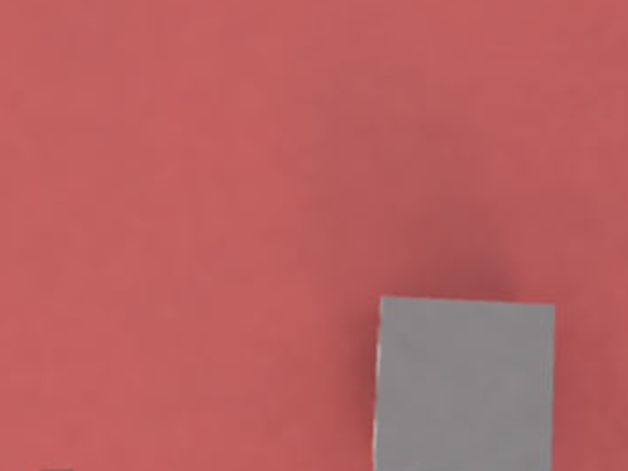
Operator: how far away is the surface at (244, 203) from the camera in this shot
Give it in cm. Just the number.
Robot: 27.4
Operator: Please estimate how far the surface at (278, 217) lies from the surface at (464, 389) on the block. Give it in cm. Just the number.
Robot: 8.6
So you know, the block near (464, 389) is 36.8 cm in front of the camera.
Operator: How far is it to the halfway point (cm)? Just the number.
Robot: 18.4
